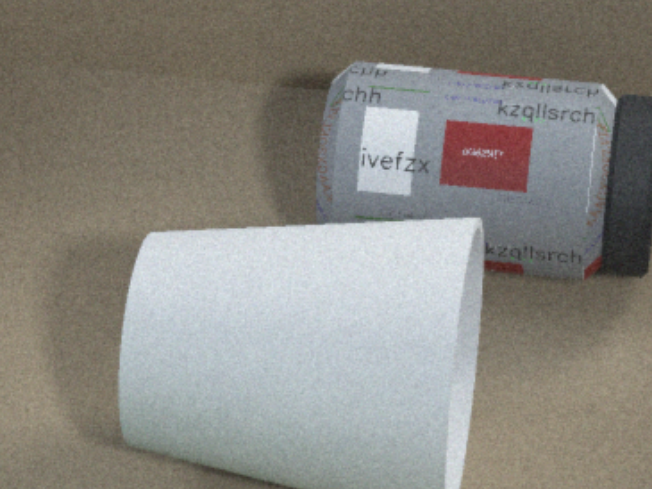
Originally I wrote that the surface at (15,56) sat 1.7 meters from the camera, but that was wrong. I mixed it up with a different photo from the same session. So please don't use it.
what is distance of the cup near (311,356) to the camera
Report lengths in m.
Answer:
0.799
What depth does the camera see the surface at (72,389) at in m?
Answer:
0.894
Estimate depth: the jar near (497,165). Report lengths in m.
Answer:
0.882
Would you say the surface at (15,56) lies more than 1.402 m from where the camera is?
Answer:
Nope.
